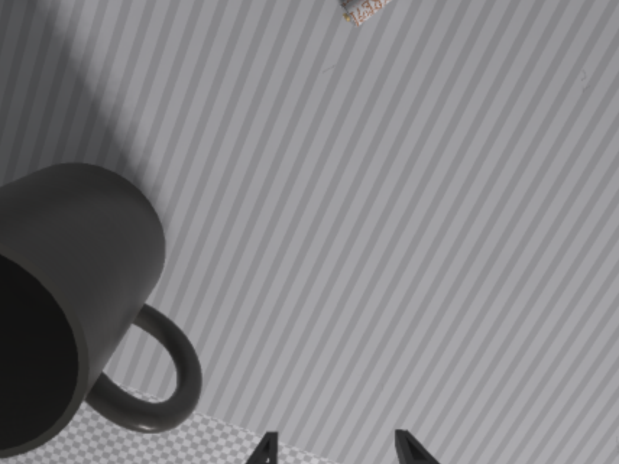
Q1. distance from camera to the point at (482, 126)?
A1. 21.9 cm

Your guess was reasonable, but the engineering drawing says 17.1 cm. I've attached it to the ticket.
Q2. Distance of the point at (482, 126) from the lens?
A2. 17.1 cm

